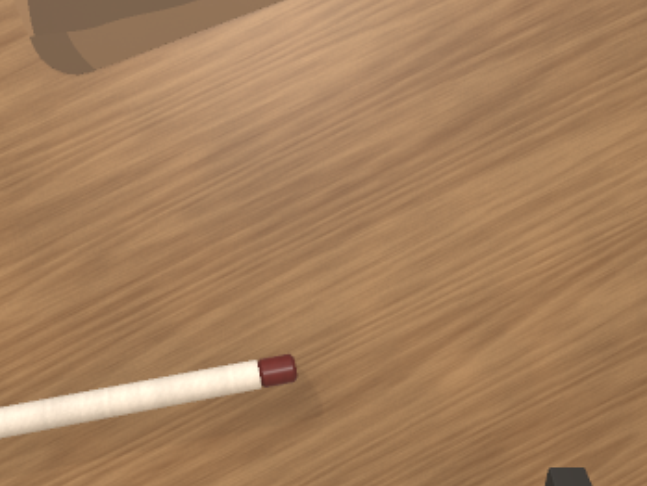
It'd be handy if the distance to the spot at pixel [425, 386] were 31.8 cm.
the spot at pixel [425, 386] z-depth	26.6 cm
